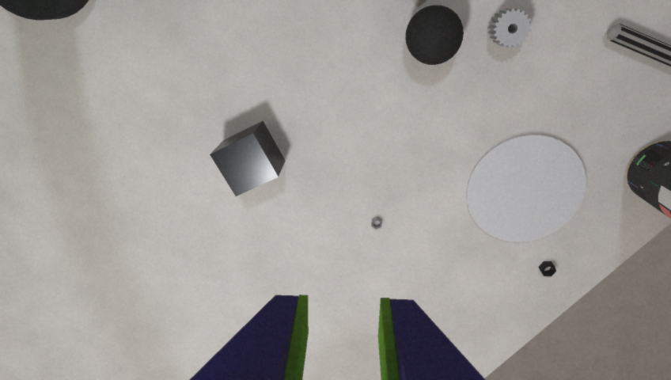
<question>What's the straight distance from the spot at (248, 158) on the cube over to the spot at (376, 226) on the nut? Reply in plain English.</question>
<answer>About 13.7 centimetres apart.</answer>
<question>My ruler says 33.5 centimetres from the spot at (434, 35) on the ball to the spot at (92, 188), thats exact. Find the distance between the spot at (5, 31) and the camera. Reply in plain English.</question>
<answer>Depth: 38.1 centimetres.</answer>
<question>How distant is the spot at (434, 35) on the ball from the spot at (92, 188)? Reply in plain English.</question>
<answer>According to the information above, 33.5 centimetres.</answer>
